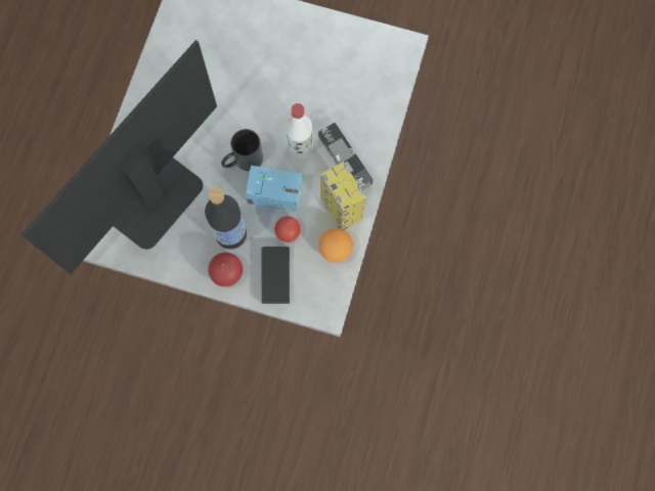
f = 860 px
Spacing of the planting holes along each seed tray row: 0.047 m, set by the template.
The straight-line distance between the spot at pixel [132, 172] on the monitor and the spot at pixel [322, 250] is 0.5 m.
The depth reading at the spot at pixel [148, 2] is 3.2 m.
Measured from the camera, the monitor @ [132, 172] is 1.8 m away.
